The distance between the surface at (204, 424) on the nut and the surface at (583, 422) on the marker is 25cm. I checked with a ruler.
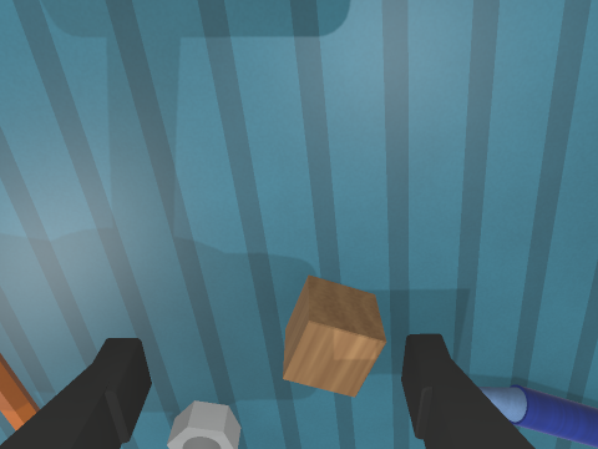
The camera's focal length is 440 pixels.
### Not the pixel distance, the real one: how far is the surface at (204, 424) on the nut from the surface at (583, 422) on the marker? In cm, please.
25cm

